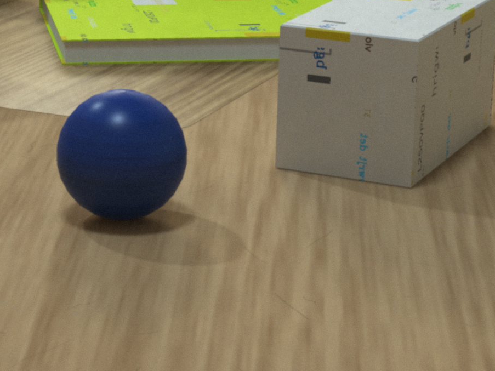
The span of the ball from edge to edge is 5.5 cm.
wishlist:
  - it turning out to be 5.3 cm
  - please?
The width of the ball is 5.5 cm.
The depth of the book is 112.2 cm.
